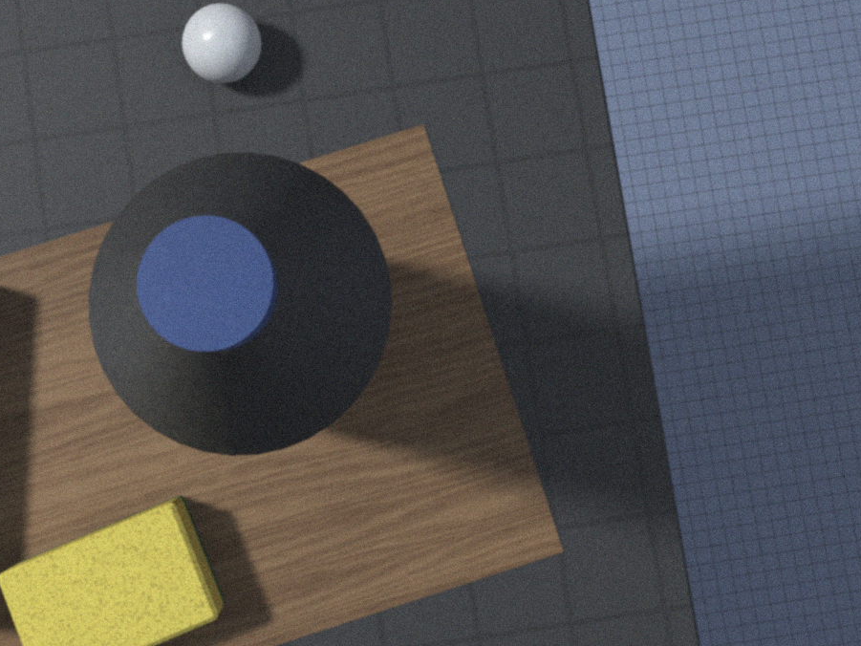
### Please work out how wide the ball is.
3.7 cm.

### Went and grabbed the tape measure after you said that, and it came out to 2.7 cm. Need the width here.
2.7 cm.

